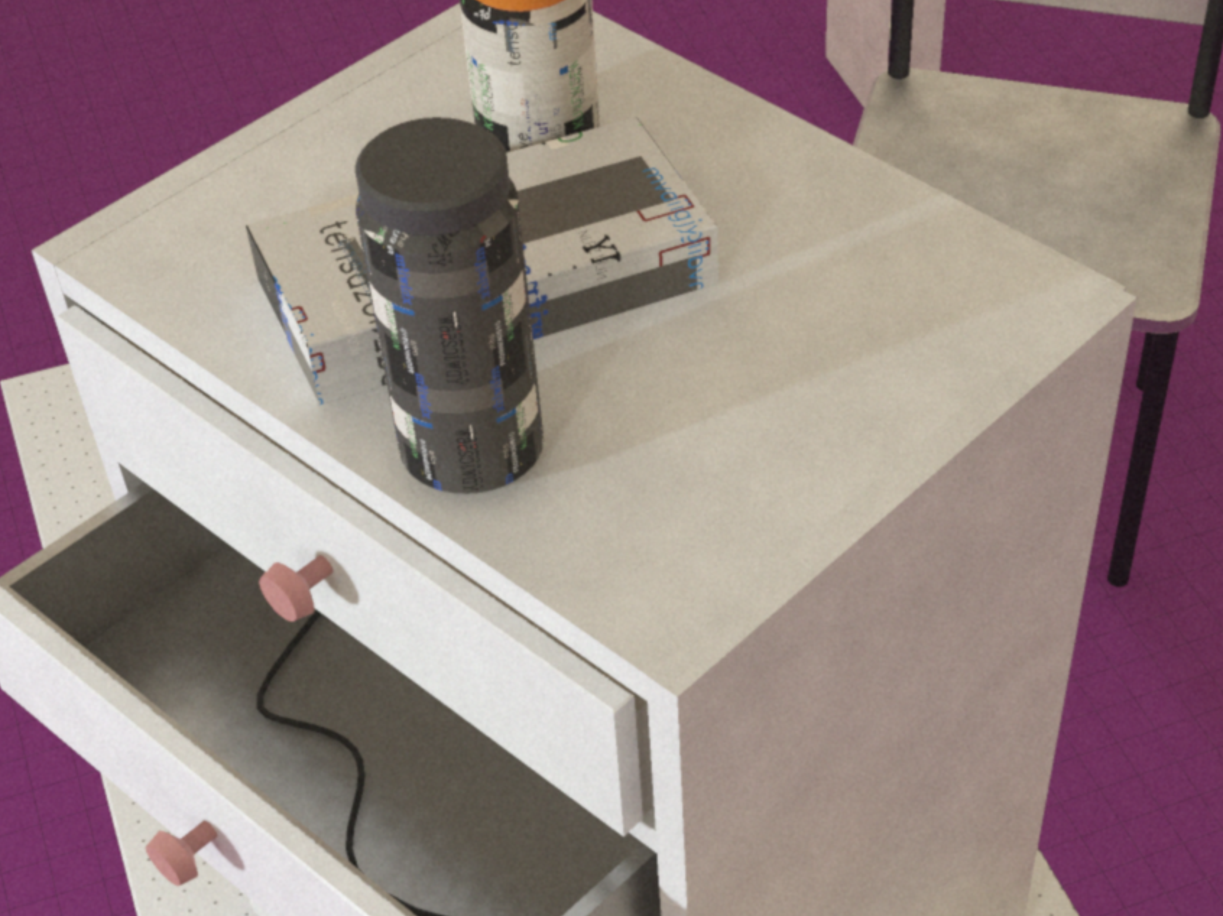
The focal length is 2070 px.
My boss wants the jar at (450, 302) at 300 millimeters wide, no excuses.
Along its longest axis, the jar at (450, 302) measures 156 millimeters.
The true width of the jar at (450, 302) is 60 millimeters.
